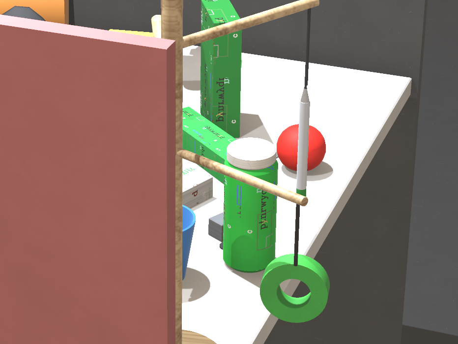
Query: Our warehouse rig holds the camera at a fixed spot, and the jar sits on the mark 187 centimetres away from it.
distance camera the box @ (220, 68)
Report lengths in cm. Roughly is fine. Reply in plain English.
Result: Depth: 221 centimetres.
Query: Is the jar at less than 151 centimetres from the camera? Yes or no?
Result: no
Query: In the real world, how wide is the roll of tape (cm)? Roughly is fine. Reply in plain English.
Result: 7 centimetres
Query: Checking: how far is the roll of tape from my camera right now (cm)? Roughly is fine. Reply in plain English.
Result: That's 154 centimetres.
